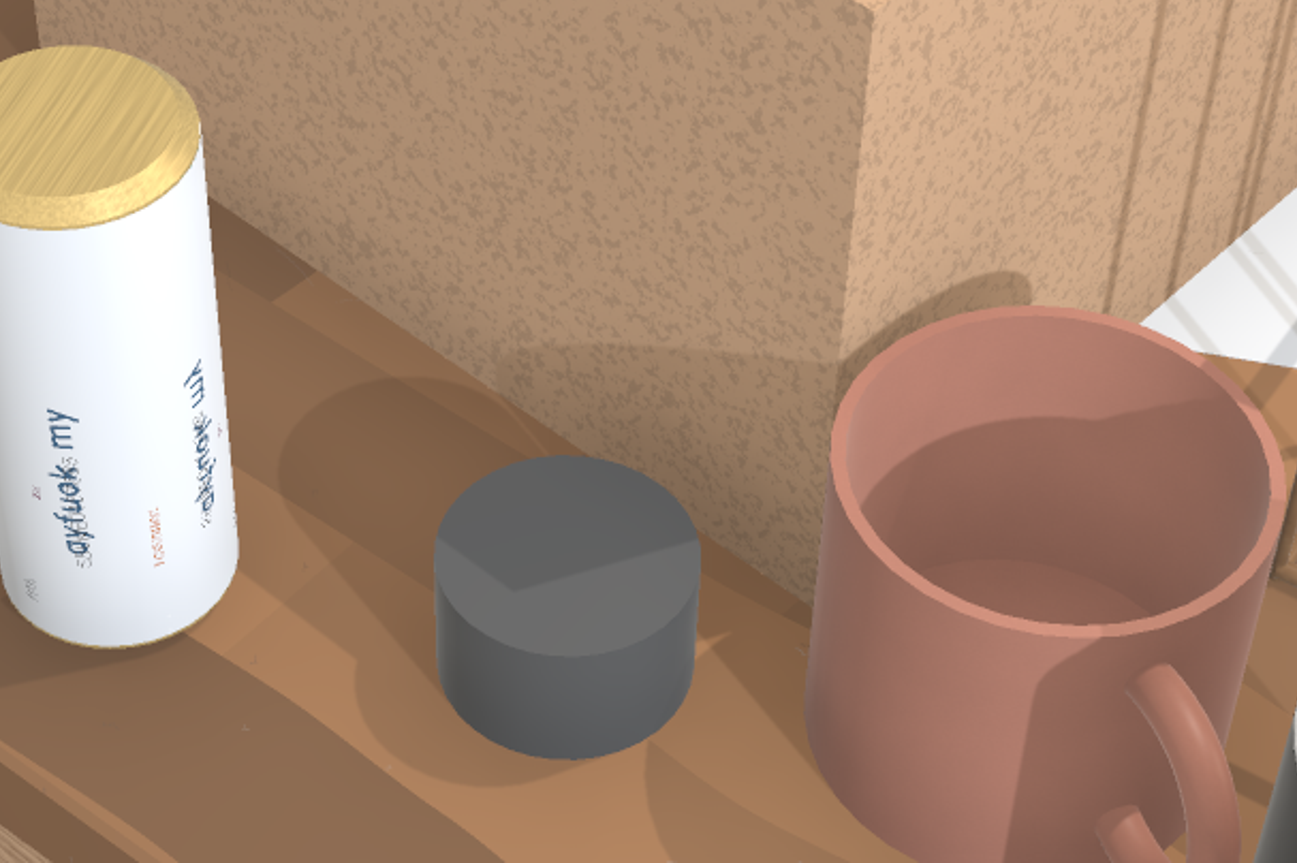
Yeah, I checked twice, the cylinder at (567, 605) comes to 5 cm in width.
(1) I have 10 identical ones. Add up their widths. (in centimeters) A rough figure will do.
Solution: 50
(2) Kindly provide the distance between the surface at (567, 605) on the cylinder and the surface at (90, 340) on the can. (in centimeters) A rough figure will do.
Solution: 11
